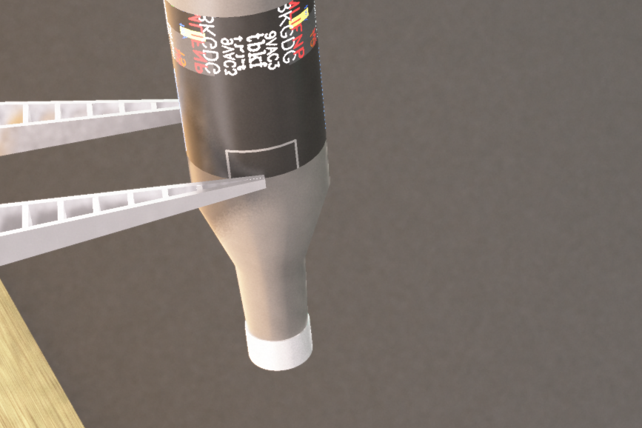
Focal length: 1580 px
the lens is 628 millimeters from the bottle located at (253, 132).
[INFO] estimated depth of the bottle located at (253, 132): 628 millimeters.
